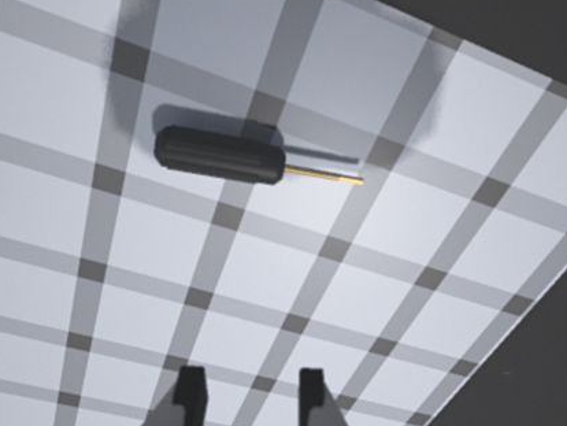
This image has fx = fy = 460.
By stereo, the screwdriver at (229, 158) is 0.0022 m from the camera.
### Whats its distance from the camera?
I think there's been a mix-up: it looks like 0.182 m, not 0.0022 m.

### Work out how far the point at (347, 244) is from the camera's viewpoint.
The point at (347, 244) sits about 0.223 m away.

